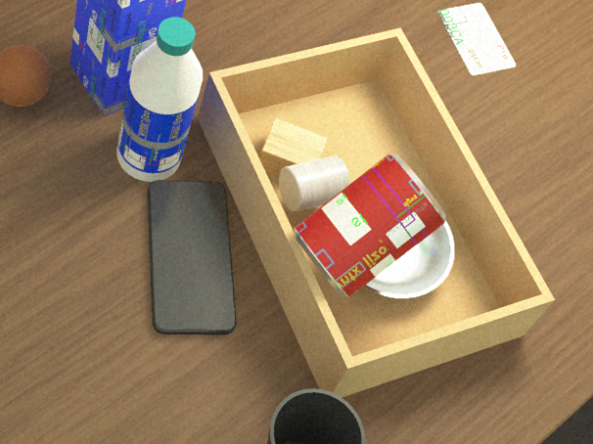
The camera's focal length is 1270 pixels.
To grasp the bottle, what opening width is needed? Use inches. 2.3
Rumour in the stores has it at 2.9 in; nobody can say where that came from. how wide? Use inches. 2.3
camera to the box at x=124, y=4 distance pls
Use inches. 41.5
